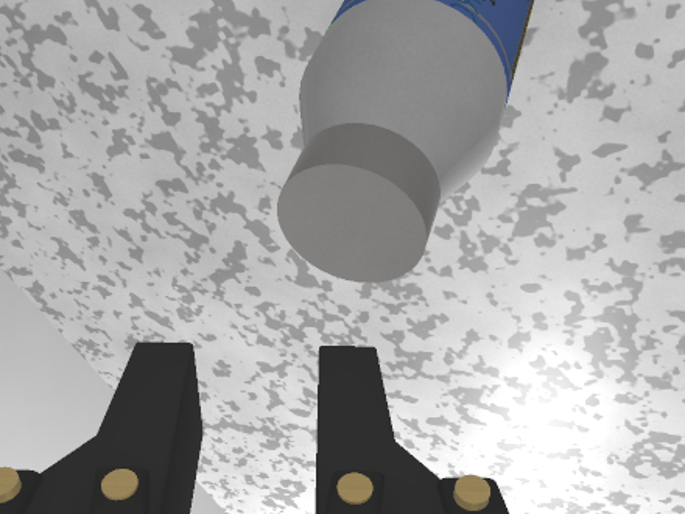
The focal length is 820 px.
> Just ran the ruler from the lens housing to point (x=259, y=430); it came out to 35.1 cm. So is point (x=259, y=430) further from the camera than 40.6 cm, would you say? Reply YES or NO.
NO.
